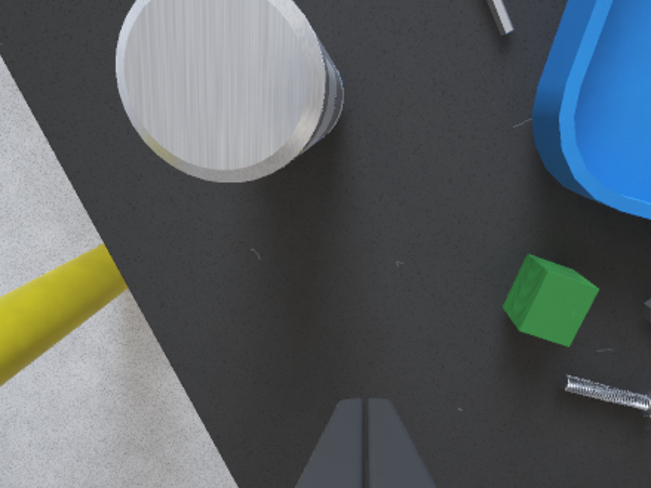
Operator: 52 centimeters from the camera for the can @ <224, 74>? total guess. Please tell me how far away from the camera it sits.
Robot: 11.4 centimeters, roughly.
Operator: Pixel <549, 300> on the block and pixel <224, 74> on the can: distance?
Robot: Looks like 20 centimeters.
